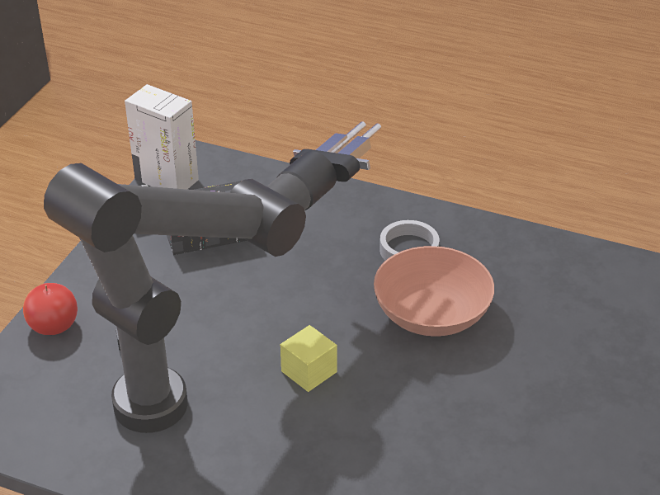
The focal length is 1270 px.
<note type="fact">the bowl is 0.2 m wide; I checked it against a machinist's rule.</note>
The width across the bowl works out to 0.2 m.
